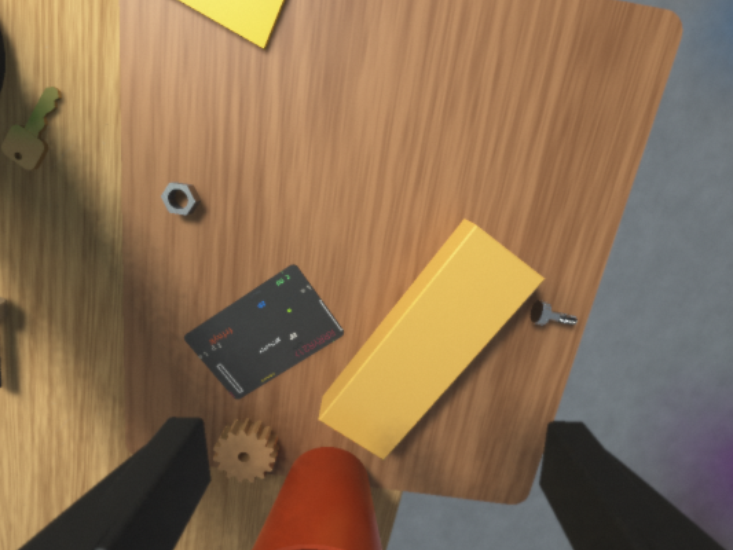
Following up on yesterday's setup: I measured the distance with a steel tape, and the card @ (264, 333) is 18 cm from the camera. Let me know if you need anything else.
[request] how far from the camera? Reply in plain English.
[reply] No need to estimate: it's 18 cm.
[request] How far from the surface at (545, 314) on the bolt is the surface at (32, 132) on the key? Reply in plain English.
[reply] 21.8 cm
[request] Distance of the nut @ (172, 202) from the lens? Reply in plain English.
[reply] The depth is 16.3 cm.
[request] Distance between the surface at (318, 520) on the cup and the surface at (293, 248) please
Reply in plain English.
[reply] Straight line: 10.6 cm.
